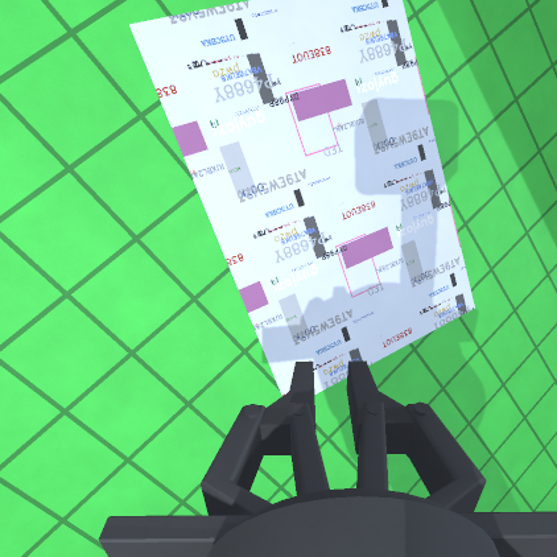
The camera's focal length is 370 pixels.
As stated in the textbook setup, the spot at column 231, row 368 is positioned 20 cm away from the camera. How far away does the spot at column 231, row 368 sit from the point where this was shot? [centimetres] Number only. 20
